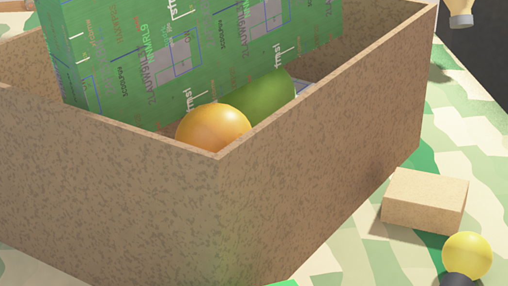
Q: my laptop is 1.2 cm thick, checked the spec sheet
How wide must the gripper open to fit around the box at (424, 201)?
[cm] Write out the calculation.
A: Depth ≈ 75.5 cm
Endpoints: (385, 192), (463, 209)
Apparent span = √((463 - 385)² + (209 - 192)²) = 80 px
Focal length ≈ 790 px
Actual span = depth · apparent span / focal length = 75.5 · 80 / 790 = 7.6 cm
